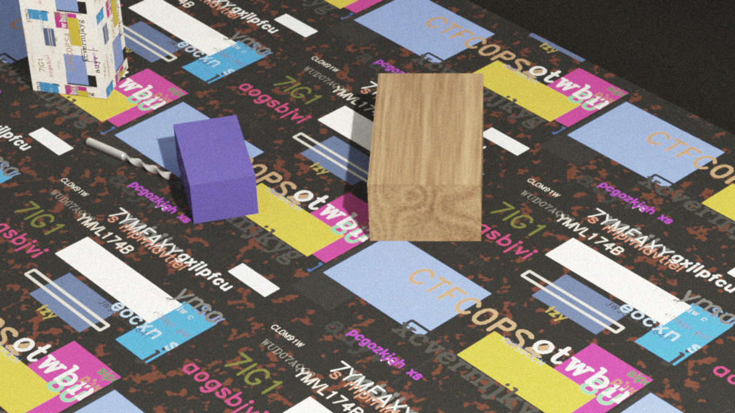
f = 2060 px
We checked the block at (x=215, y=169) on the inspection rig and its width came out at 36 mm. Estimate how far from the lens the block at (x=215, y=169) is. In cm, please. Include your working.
Real size: about 3.6 cm (as stated)
Edges: (181, 174), (251, 163)
Size in the image = sqrt((251 - 181)^2 + (174 - 163)^2) = 71 px
Distance = focal length * real size / size in the image = 2060 * 3.6 / 71 = 104.5 cm
